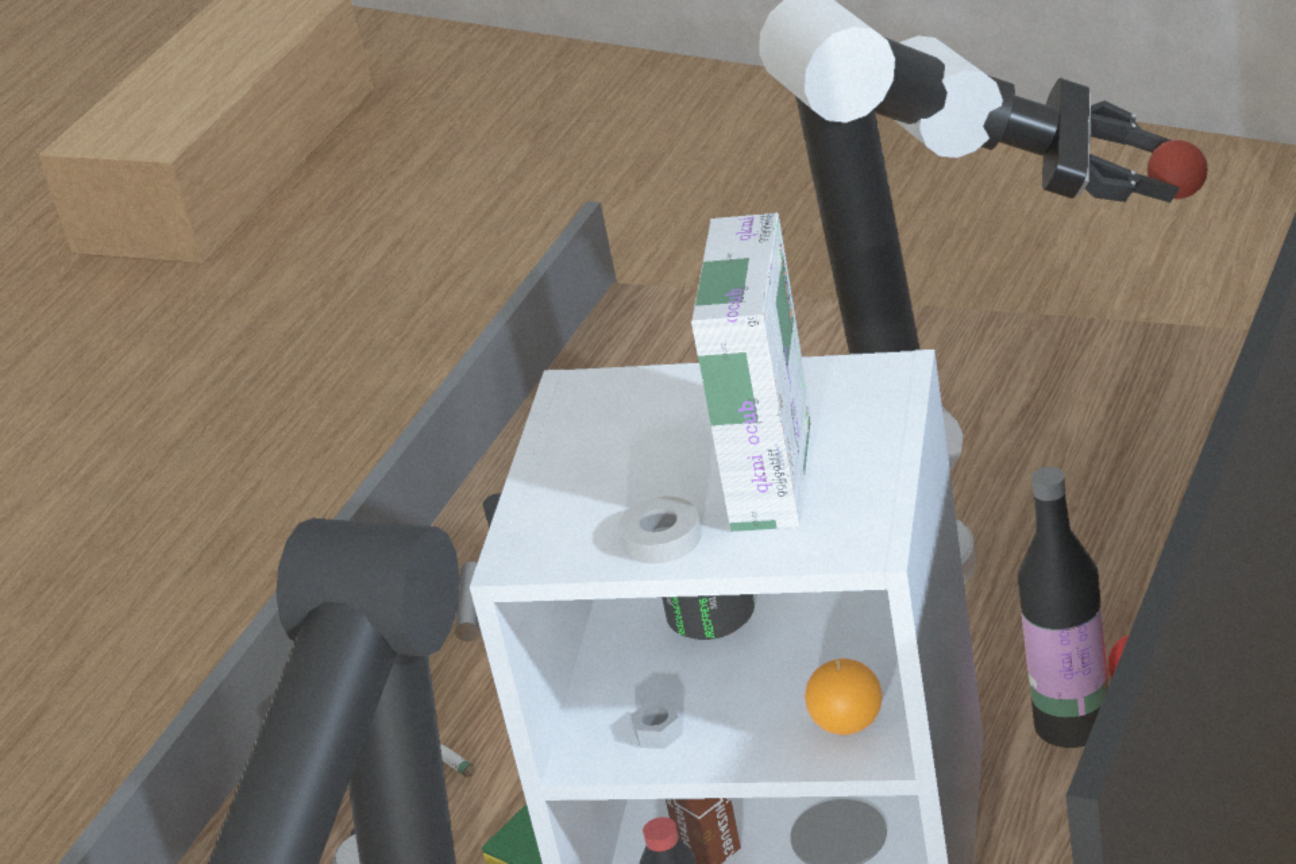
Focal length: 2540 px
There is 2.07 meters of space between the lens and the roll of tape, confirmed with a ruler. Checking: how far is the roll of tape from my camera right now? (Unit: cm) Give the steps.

Distance ≈ 207.0 cm (from the question)
No estimate is needed, so the answer is 207.0 cm.
